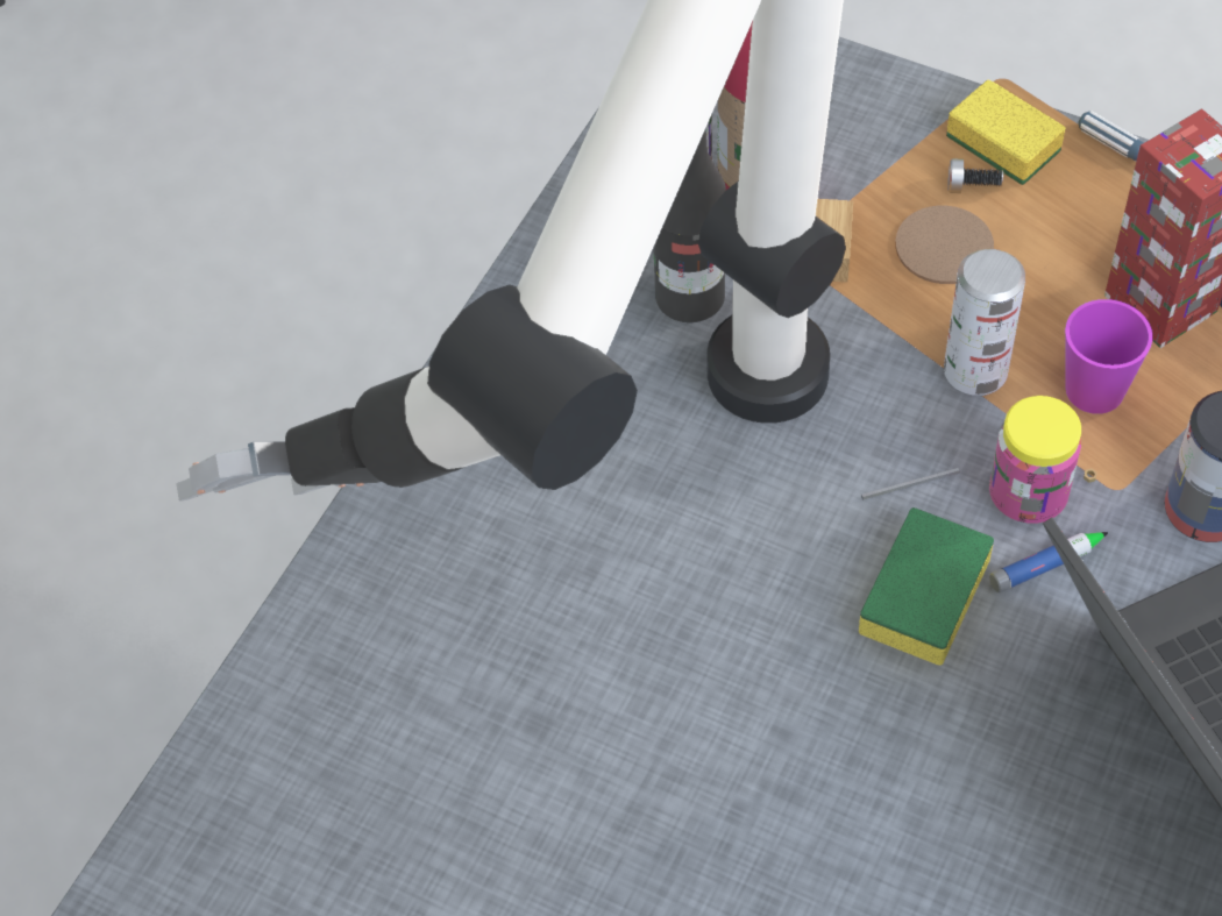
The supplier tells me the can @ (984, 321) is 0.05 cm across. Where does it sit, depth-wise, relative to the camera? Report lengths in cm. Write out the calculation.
0.05 cm can't be right, so I'll go by the picture.
Physical size ~ 5.1 cm
Endpoints: (951, 316), (1015, 327)
Size in the image = sqrt((1015 - 951)**2 + (327 - 316)**2) = 65 px
Focal length ~ 2160 px
Depth = focal length * physical size / size in the image = 2160 * 5.1 / 65 = 169.5 cm
